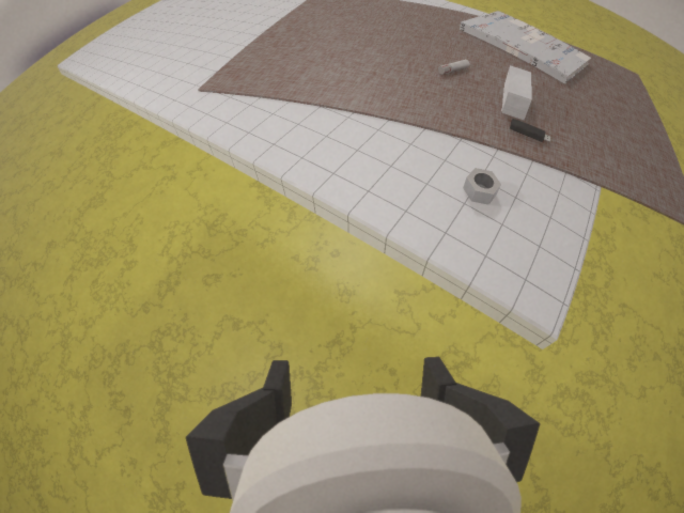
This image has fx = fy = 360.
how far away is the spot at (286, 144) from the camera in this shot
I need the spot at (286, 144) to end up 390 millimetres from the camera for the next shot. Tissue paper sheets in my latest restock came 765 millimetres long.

Approx. 311 millimetres

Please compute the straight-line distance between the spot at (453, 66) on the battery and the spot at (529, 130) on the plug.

Approx. 125 millimetres

